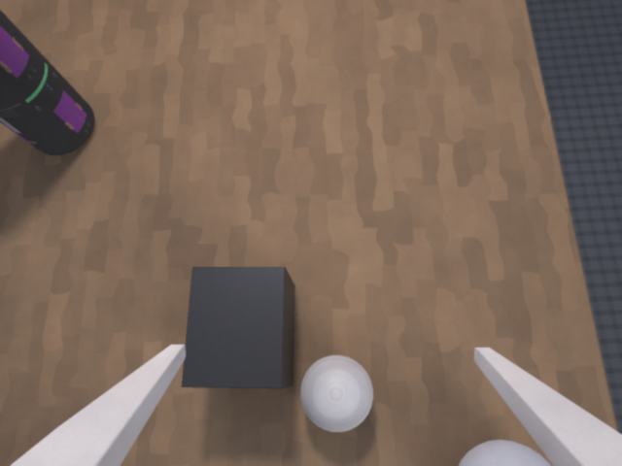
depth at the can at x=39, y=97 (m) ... 0.296
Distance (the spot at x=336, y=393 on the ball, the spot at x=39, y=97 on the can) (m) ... 0.266
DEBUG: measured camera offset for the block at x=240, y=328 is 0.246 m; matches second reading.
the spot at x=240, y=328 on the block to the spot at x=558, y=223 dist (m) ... 0.226
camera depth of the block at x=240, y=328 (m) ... 0.246
